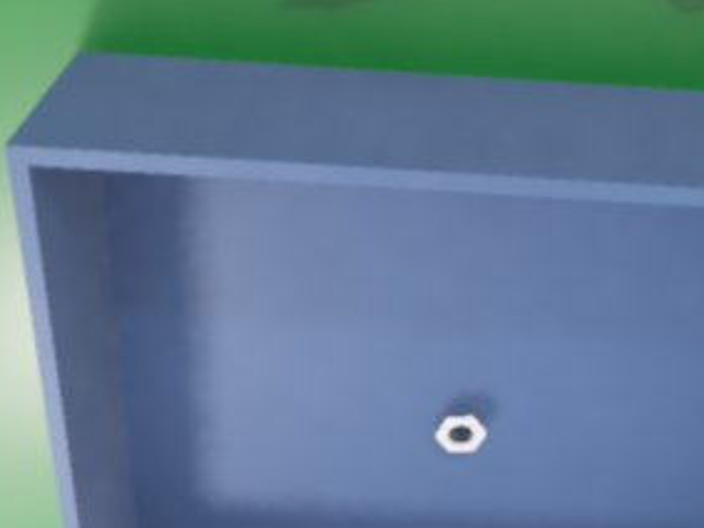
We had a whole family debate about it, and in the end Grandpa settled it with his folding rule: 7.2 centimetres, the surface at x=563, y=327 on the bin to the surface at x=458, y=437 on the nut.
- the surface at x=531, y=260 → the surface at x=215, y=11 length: 15.8 centimetres
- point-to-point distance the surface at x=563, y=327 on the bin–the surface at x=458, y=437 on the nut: 7.2 centimetres
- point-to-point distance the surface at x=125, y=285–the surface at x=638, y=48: 22.5 centimetres
